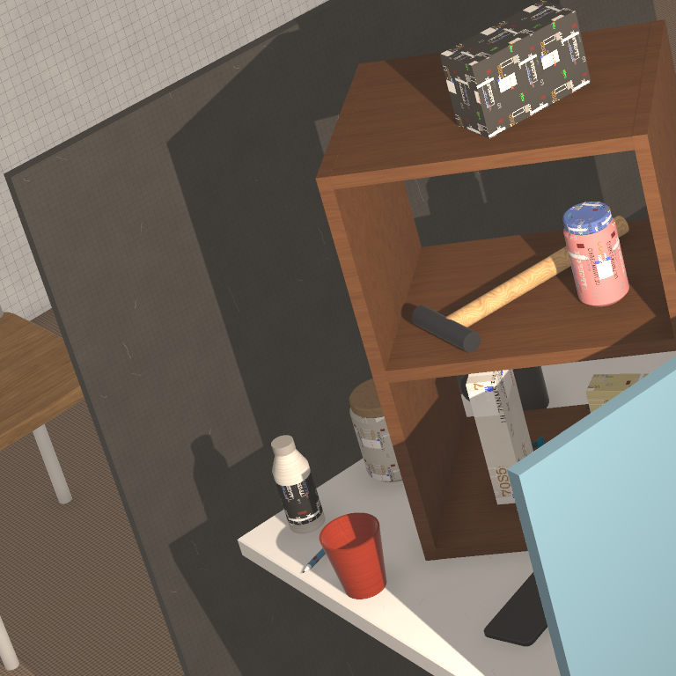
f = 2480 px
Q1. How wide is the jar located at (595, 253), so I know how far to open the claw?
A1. Something like 0.06m.

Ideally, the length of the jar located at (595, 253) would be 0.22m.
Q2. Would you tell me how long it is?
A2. About 0.13m.

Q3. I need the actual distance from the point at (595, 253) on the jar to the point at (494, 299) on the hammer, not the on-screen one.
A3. Somewhere around 0.15m.

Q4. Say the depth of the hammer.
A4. The camera is 3.1m from the hammer.

